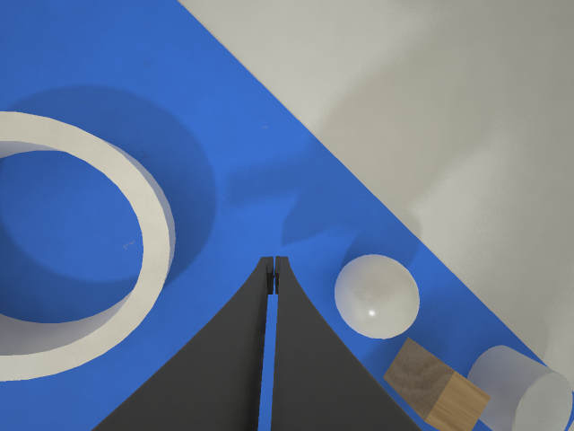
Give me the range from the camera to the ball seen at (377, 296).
124 millimeters
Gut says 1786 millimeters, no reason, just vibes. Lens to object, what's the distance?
124 millimeters
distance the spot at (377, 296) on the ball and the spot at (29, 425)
167 millimeters
